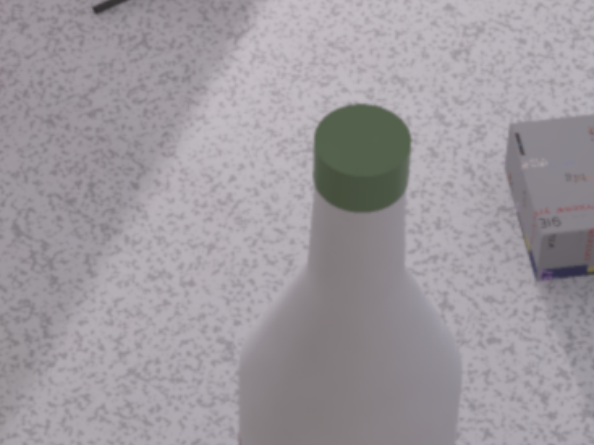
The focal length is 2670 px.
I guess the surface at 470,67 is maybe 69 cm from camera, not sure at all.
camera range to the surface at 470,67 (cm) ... 125.5
